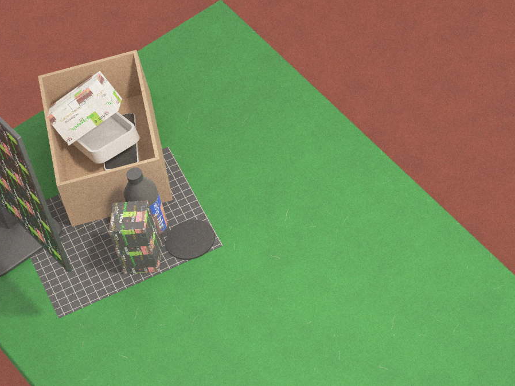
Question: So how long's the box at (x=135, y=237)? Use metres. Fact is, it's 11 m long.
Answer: 11 m can't be right. It looks like about 0.14 m.

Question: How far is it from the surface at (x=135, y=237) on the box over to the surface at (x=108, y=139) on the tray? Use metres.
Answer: ~0.33 m.

